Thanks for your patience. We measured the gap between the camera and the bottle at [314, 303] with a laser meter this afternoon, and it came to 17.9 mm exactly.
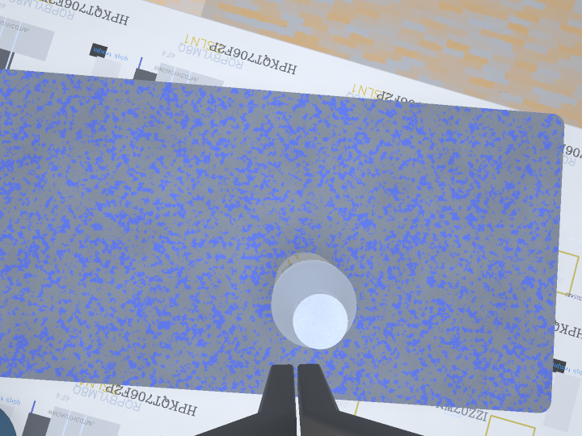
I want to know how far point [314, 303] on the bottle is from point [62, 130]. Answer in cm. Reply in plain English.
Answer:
Around 29 cm.
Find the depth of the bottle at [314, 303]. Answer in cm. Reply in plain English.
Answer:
That 17.9 mm doesn't fit this picture. I'd estimate 17.9 cm.
